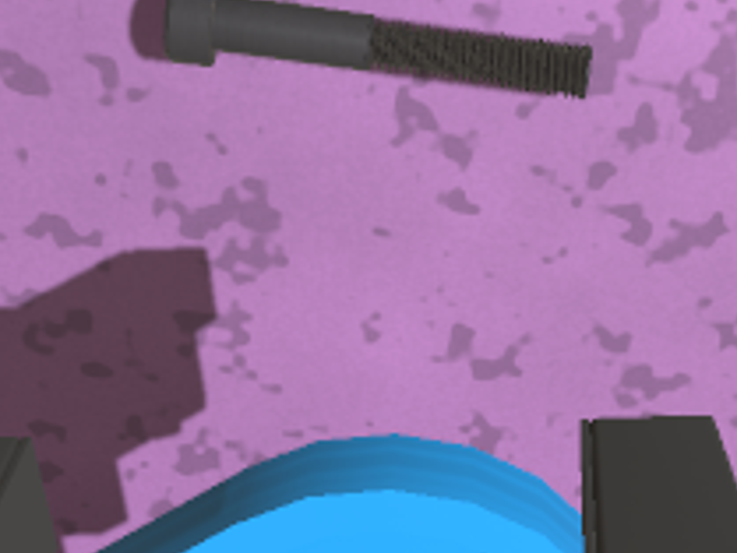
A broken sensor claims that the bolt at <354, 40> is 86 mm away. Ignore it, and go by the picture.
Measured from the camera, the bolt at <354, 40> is 164 mm away.
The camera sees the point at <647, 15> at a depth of 167 mm.
